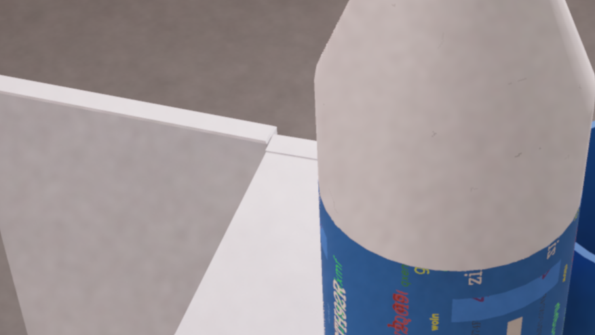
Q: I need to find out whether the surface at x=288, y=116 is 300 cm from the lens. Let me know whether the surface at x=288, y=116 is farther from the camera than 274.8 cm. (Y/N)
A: N
